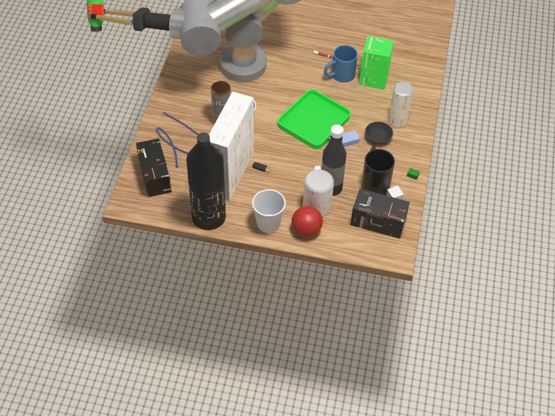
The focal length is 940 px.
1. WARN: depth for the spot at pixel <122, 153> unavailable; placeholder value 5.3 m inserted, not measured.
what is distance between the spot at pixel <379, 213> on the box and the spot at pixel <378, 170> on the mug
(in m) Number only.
0.18
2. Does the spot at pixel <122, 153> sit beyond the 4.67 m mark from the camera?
No
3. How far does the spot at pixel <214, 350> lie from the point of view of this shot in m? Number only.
2.98
